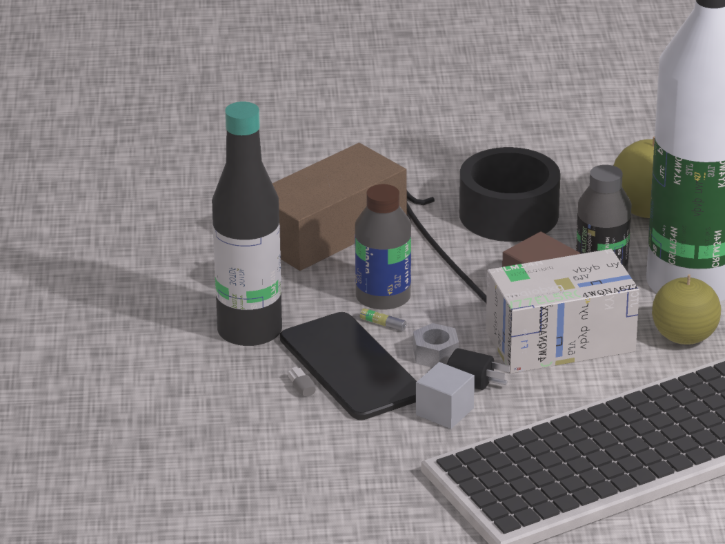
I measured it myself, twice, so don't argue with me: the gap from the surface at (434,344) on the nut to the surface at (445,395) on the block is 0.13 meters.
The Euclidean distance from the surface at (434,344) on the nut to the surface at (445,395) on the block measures 0.13 meters.
